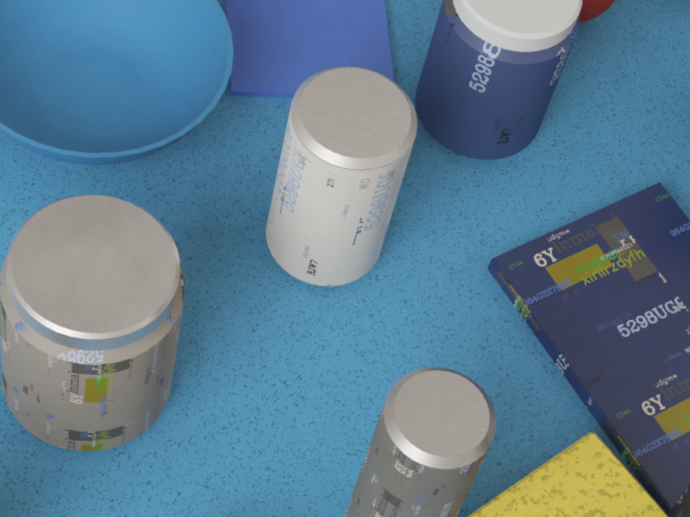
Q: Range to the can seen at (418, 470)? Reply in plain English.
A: 85 cm from the camera.
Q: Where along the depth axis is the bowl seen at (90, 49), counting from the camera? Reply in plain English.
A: Its depth is about 110.2 cm.
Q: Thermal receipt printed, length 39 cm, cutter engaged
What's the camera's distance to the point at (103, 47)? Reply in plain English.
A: Depth: 110.4 cm.
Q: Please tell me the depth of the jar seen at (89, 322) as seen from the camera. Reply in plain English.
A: That's 87.2 cm.
